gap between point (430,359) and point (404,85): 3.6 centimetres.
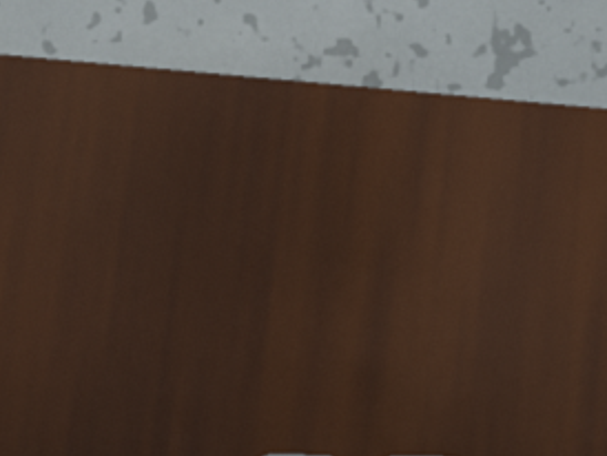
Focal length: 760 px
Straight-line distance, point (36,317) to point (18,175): 1.9 centimetres.
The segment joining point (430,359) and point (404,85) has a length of 3.6 centimetres.
